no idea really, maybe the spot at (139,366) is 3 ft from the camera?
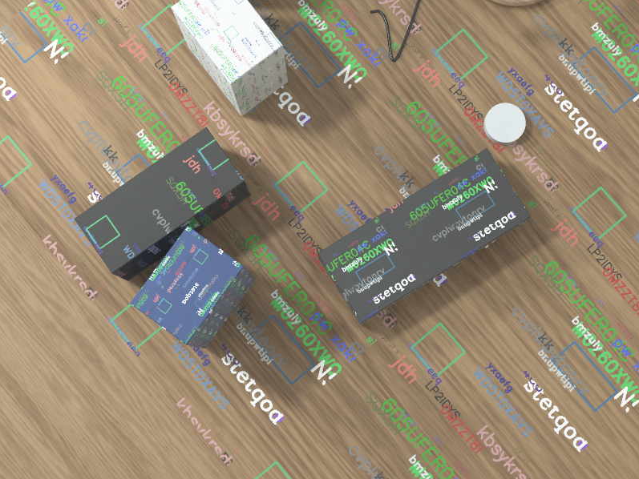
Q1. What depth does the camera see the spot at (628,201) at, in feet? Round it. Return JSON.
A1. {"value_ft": 4}

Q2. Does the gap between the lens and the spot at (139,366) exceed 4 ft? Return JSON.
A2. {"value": true}

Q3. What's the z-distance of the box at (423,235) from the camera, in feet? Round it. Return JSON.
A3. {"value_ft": 4}

